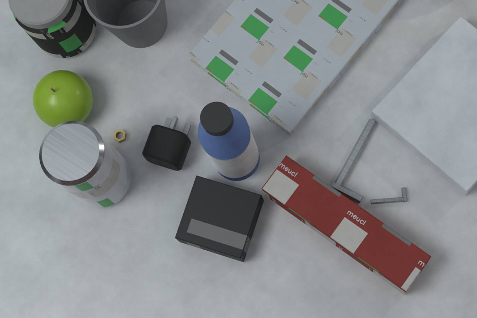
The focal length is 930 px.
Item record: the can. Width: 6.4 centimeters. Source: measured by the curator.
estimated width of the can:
6.4 centimeters
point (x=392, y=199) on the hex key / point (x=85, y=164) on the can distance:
32.1 centimeters
